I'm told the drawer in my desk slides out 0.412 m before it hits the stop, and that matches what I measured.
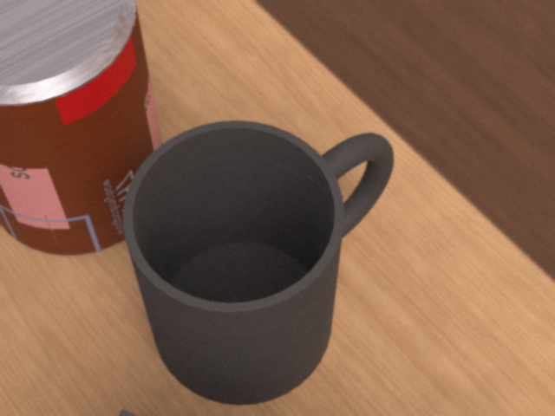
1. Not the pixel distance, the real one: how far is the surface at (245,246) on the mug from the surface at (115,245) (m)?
0.053 m
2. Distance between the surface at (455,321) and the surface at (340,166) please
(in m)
0.091 m
